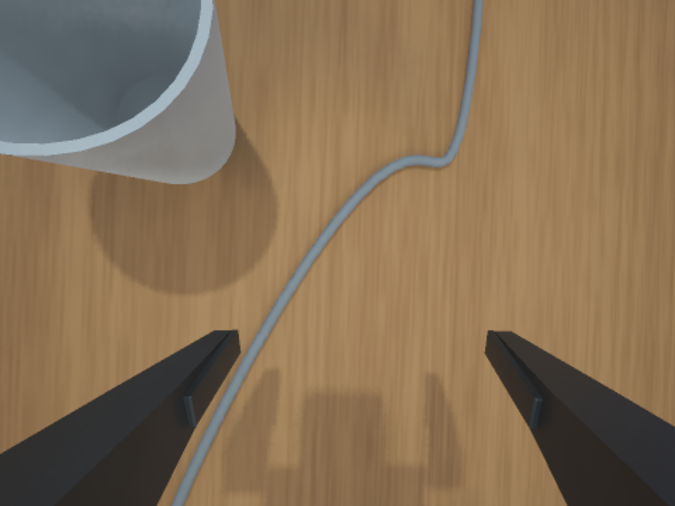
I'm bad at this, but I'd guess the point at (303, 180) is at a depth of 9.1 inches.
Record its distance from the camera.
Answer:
Approx. 7.9 inches
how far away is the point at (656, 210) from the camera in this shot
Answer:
Approx. 9 inches
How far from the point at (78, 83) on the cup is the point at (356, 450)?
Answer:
Approx. 9.6 inches
